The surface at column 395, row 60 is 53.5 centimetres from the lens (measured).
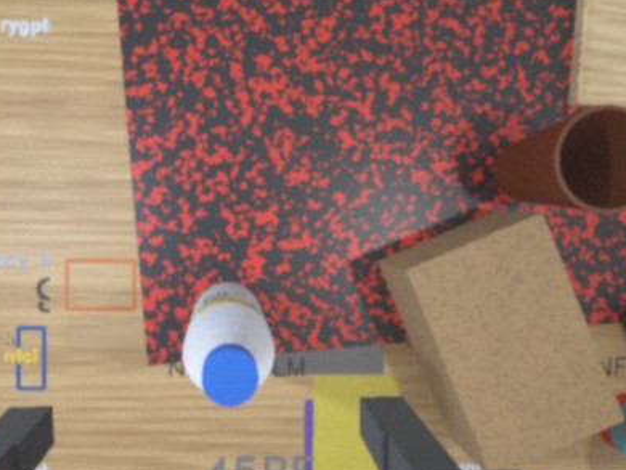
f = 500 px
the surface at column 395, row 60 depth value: 53.5 centimetres
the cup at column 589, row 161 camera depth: 52.1 centimetres
